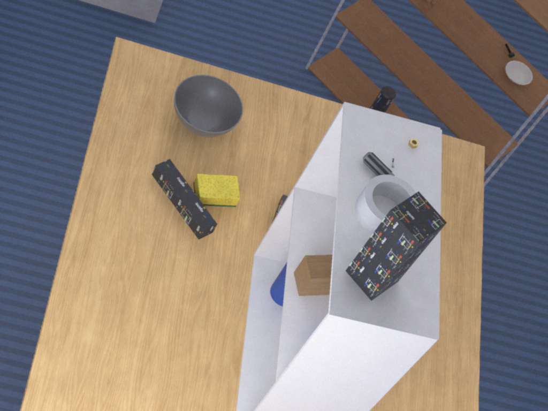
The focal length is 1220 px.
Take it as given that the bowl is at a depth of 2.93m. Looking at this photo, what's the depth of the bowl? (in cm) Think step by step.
Distance ≈ 293.0 cm (given)
Answer: 293.0 cm
